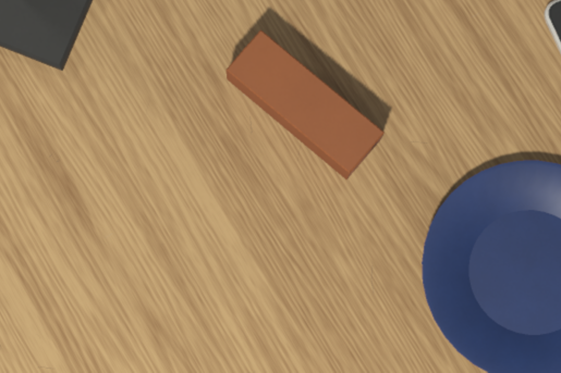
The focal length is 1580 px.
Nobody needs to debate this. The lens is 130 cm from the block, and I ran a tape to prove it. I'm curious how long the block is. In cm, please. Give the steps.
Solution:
Depth = 130.0 cm (as stated)
Opposite edges: (241, 52), (365, 155)
Span in pixels = √((365 − 241)² + (155 − 52)²) = 161 px
True span = depth × span in pixels / focal length = 130.0 × 161 / 1580 = 13.2 cm
